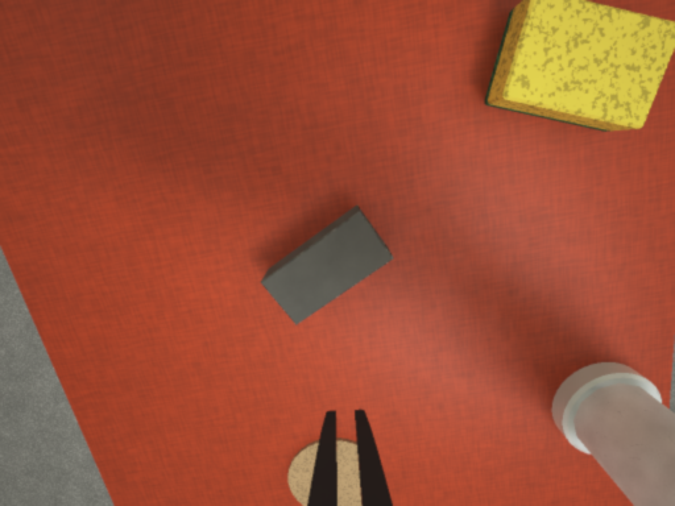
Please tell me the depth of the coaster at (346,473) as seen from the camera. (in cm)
36.6 centimetres.

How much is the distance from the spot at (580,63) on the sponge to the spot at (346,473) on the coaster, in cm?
40.1 centimetres.

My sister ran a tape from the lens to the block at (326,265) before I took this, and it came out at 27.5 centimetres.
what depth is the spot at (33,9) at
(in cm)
26.2 centimetres.

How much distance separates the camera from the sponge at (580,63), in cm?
23.9 centimetres.

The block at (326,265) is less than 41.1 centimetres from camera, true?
Yes.

